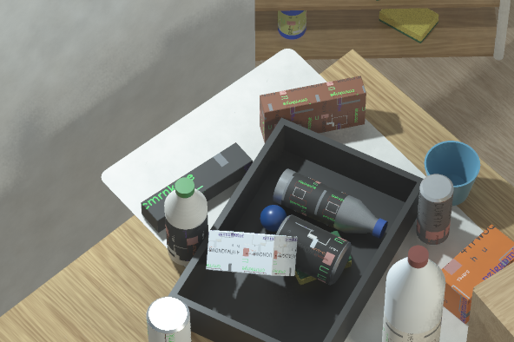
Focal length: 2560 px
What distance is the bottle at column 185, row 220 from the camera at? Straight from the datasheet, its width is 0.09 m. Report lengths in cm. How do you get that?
True size: about 9.0 cm (as stated)
Opposite edges: (165, 222), (207, 220)
Apparent size = sqrt((207 - 165)^2 + (222 - 220)^2) = 42 px
Distance from the camera = focal length * true size / apparent size = 2560 * 9.0 / 42 = 548.6 cm
